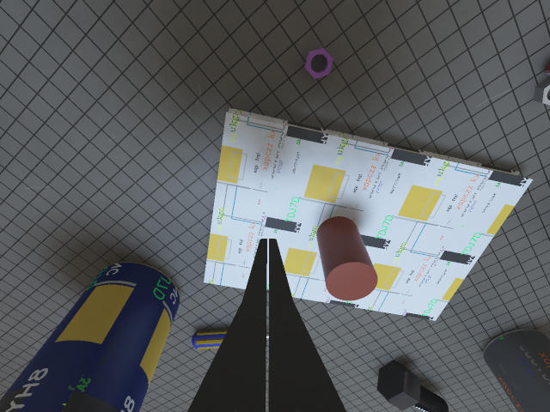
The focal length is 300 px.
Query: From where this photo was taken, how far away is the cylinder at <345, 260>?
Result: Roughly 153 millimeters.
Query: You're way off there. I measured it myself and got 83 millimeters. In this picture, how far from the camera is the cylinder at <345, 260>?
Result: That's given as 83 millimeters.
